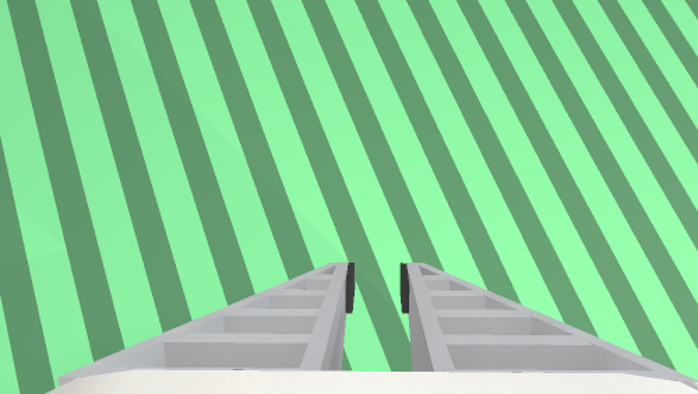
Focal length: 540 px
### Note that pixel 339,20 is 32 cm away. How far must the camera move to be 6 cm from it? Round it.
That comes to 26 cm.

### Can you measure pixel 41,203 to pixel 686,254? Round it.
Straight line: 34 cm.

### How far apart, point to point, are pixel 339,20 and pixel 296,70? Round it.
4 cm

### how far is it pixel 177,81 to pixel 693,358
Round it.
It comes to 31 cm.

